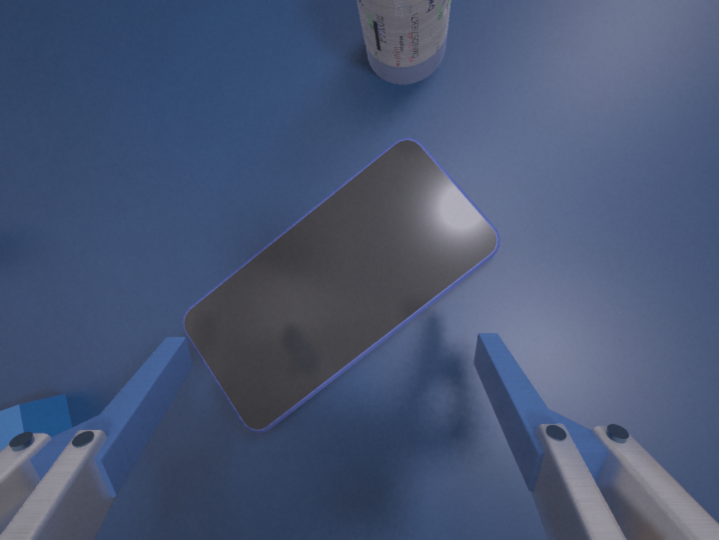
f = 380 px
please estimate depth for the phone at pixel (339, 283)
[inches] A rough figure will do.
8 in
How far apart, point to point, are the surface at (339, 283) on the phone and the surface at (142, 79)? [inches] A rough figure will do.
7 in
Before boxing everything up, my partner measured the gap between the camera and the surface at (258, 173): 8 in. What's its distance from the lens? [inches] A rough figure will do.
8 in
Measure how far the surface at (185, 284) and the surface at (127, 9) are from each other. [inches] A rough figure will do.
7 in
